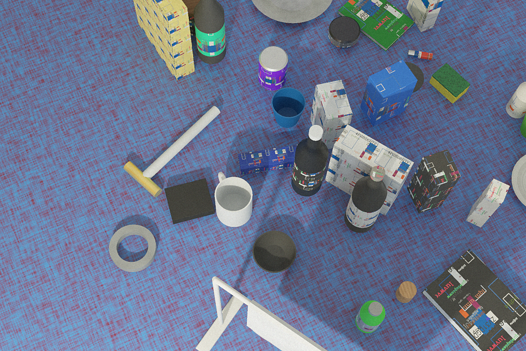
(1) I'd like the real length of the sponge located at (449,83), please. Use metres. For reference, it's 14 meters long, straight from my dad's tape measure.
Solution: I think there's been a mix-up: it looks like 0.09 meters, not 14 meters.
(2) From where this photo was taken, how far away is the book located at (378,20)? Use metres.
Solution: 2.18 meters.
